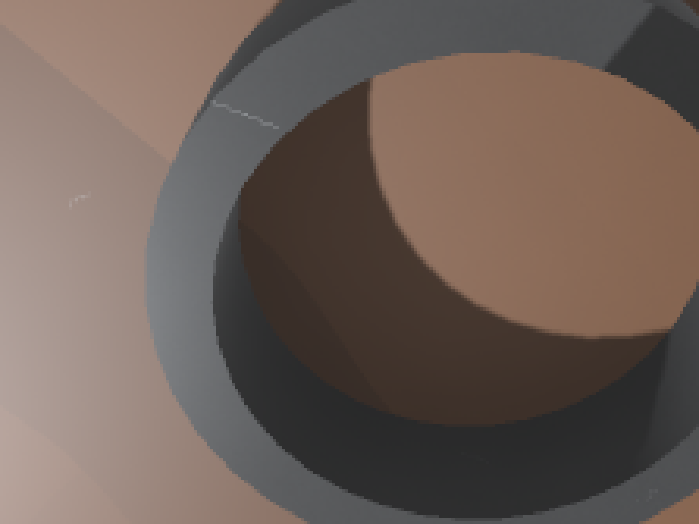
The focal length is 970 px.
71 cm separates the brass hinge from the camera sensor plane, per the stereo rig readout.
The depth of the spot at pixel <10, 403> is 17.7 cm.
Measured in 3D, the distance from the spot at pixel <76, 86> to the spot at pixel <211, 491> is 8 cm.
